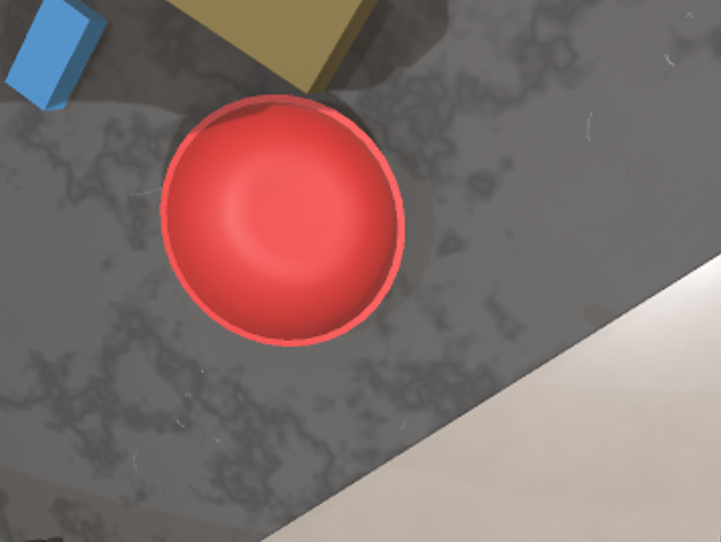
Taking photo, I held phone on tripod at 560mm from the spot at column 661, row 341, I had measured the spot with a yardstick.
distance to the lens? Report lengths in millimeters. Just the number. 560
